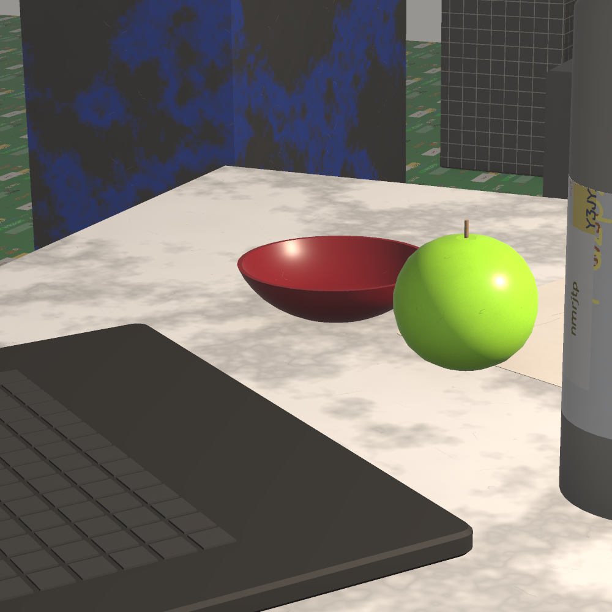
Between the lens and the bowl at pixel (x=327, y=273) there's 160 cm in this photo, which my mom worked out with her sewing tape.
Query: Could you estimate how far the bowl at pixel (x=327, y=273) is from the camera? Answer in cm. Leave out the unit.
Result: 160
